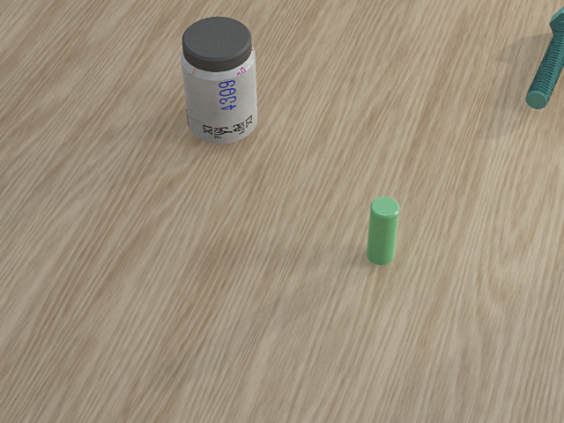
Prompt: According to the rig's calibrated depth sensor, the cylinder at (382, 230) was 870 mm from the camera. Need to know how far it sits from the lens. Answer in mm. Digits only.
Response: 870

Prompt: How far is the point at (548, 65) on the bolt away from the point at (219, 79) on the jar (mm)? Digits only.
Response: 340

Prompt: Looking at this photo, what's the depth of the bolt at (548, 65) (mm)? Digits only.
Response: 1040

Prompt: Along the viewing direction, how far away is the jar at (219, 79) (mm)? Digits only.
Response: 939

